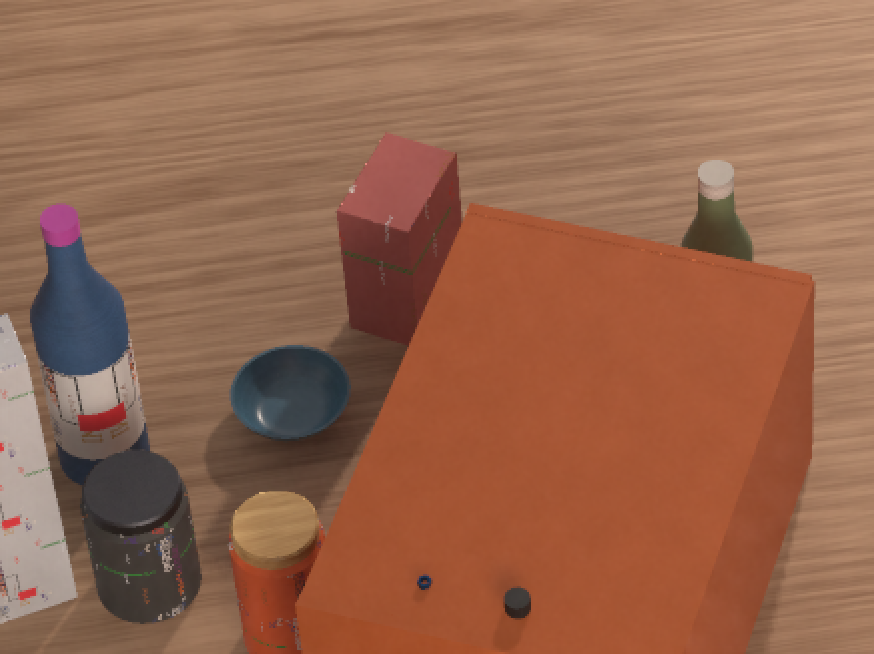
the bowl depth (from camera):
3.5 metres
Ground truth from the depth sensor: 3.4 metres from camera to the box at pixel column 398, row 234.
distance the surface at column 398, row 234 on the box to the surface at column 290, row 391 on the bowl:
0.2 metres
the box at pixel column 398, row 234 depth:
3.4 metres
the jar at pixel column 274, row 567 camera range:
3.2 metres
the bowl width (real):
0.1 metres
